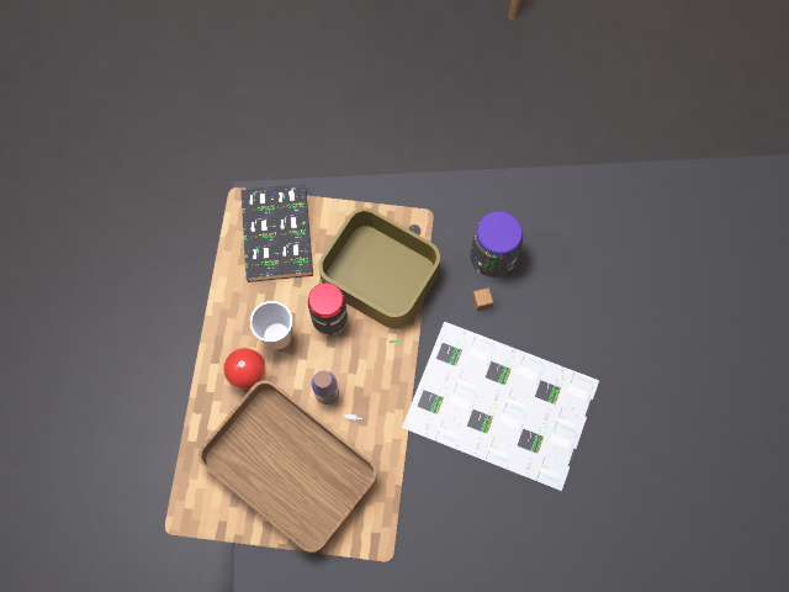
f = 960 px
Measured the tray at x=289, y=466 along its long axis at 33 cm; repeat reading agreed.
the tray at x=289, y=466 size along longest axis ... 33 cm.
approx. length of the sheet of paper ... 36 cm.
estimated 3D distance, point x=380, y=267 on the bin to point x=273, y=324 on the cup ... 27 cm.
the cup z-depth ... 211 cm.
